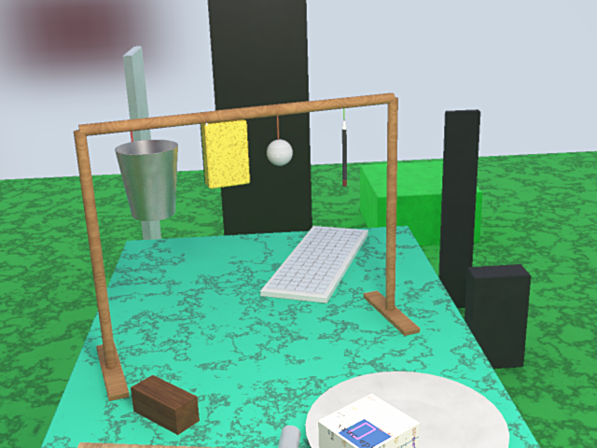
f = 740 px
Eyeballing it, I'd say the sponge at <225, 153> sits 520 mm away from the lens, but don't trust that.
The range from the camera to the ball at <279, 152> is 1119 mm.
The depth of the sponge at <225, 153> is 1107 mm.
